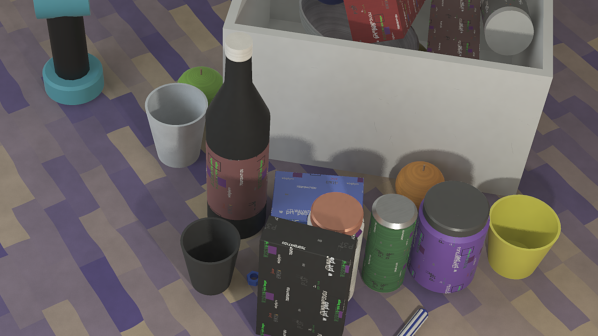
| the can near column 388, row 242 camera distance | 47.9 inches |
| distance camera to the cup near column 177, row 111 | 55.9 inches |
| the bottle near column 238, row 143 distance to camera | 47.5 inches |
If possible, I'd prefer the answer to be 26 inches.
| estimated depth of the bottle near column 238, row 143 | 47.5 inches |
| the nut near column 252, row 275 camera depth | 51.1 inches |
